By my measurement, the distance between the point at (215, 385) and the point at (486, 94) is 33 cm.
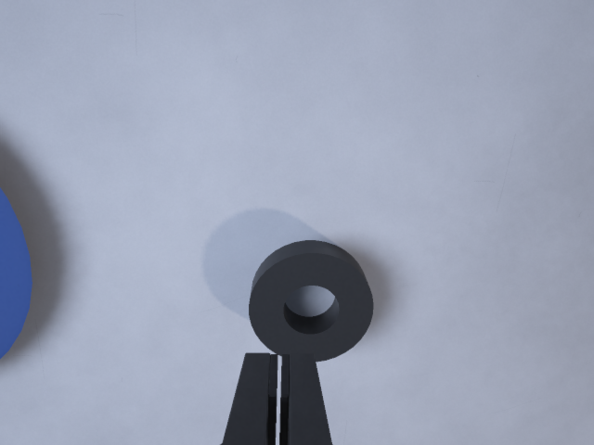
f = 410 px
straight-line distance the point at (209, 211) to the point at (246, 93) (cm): 9
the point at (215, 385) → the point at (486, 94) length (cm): 33
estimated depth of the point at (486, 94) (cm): 30
